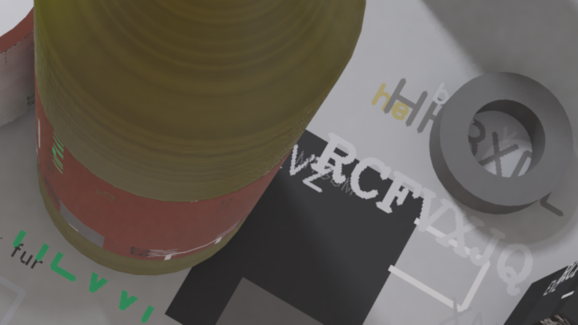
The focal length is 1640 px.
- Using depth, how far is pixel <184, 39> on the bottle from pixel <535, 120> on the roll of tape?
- 302 millimetres.
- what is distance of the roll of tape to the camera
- 666 millimetres.
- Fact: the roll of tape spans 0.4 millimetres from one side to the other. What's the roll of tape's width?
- 0.4 millimetres can't be right. It looks like about 58 millimetres.
